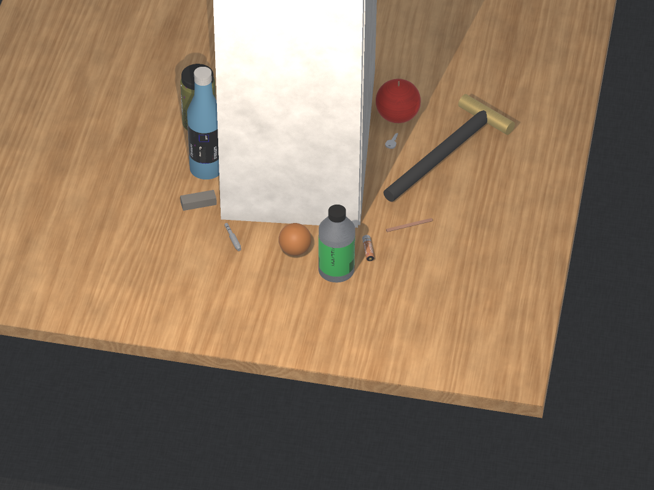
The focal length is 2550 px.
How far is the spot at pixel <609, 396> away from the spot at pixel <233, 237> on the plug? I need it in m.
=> 0.97 m
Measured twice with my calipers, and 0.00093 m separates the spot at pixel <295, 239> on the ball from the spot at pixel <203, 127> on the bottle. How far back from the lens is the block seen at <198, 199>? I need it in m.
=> 4.47 m
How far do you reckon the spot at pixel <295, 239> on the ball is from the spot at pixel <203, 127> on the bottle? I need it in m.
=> I think there's been a mix-up: it looks like 0.26 m, not 0.00093 m.
